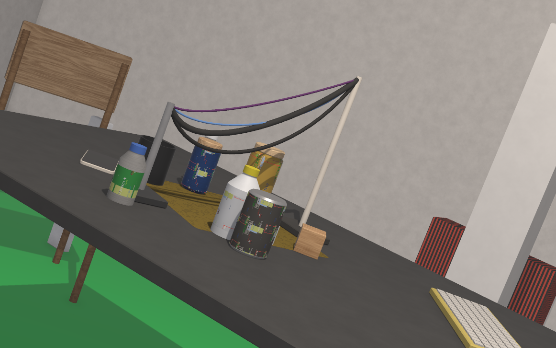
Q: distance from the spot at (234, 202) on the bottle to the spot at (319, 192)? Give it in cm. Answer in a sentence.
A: The straight-line distance between the spot at (234, 202) on the bottle and the spot at (319, 192) is 384 centimetres.
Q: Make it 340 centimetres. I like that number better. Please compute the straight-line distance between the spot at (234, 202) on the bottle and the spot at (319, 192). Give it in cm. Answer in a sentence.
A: The segment joining the spot at (234, 202) on the bottle and the spot at (319, 192) has a length of 384 centimetres.
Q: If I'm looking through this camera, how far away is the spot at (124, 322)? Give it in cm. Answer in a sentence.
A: Seen from the camera, the spot at (124, 322) lies at a depth of 308 centimetres.
